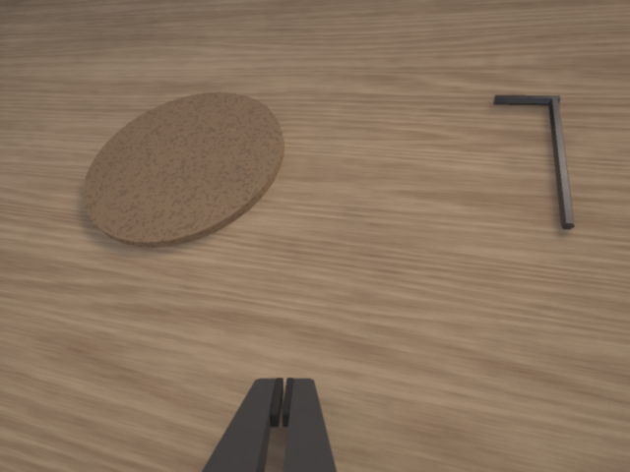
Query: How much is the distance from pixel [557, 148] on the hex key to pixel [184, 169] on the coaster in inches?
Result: 5.8in
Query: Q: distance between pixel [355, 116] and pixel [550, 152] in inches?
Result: 3.1in
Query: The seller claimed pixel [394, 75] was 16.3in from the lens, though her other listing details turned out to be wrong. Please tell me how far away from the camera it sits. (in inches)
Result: 7.6in
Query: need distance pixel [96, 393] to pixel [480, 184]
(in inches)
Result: 5.9in
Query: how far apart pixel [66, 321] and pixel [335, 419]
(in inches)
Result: 4in
